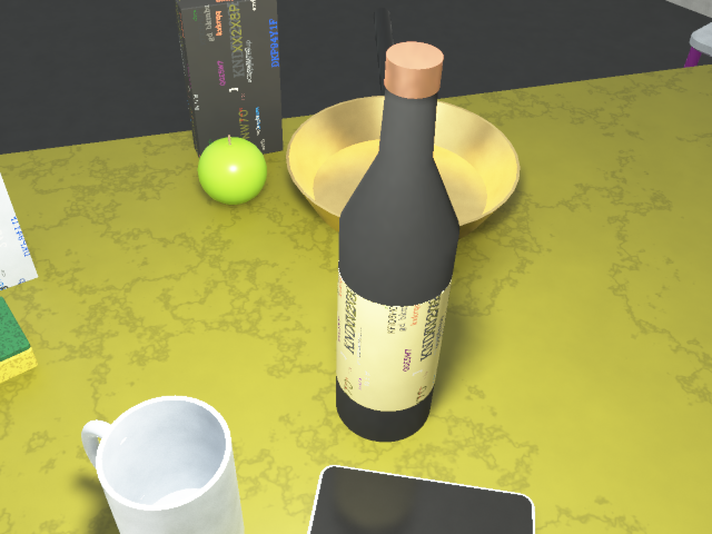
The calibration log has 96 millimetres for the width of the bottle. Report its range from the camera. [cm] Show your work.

Physical span ≈ 9.6 cm (as stated)
Endpoints: (340, 240), (456, 244)
Span in pixels = sqrt((456 - 340)^2 + (244 - 240)^2) = 116 px
Focal length ≈ 740 px
Distance = focal length * physical span / span in pixels = 740 * 9.6 / 116 = 61.2 cm
